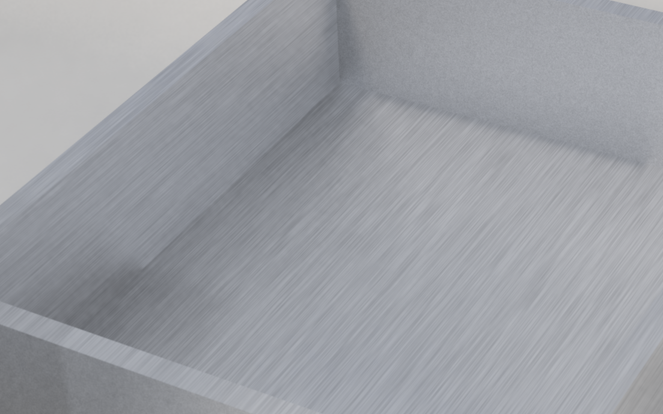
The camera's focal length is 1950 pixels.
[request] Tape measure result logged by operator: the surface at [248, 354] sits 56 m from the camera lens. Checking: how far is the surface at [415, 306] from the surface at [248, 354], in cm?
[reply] approximately 5.3 cm
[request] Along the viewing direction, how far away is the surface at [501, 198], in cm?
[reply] approximately 62.5 cm
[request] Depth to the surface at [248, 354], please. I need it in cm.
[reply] 56 m can't be right. It looks like about 56.5 cm.
